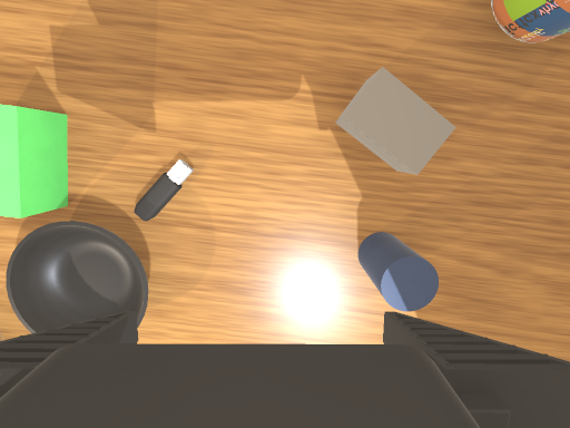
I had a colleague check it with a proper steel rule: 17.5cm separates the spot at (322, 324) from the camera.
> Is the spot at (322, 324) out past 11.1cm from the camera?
yes
